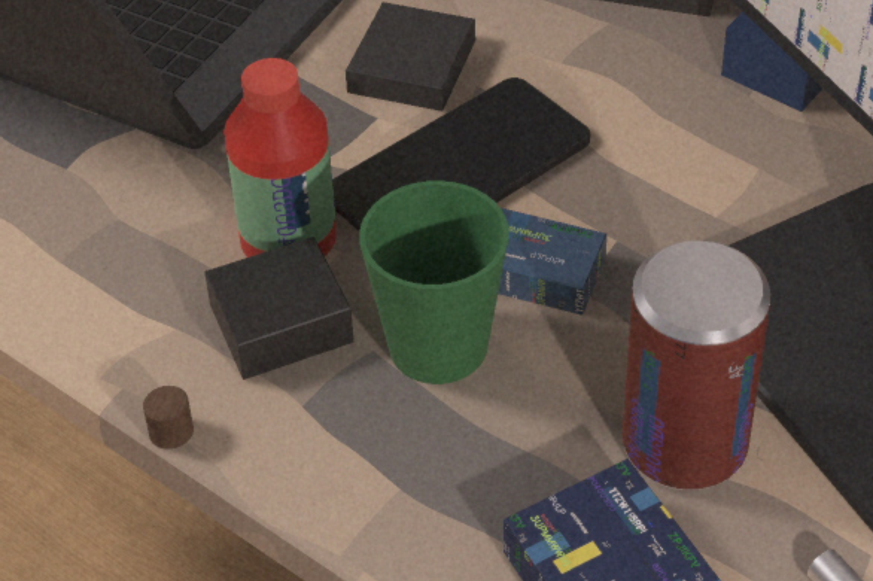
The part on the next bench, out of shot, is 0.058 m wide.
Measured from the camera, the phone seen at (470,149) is 1.082 m away.
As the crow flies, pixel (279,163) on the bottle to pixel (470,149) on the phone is 0.155 m.
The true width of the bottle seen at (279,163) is 0.055 m.
